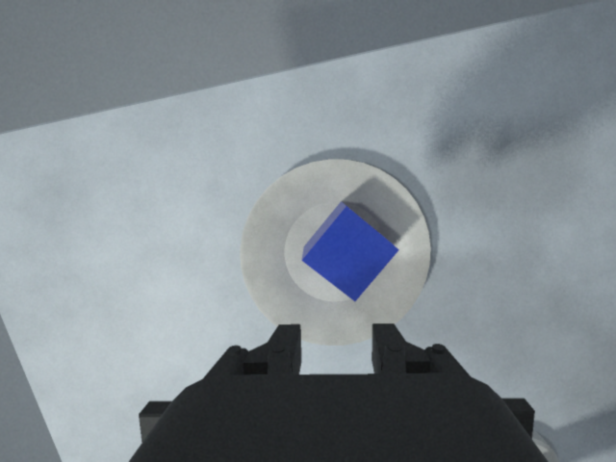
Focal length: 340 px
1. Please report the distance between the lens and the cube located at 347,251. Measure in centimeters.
24 centimeters
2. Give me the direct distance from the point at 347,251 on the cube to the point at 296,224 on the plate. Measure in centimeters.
6.5 centimeters
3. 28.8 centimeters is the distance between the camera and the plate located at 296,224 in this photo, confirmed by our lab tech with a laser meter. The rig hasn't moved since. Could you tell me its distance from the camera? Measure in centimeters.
28.8 centimeters
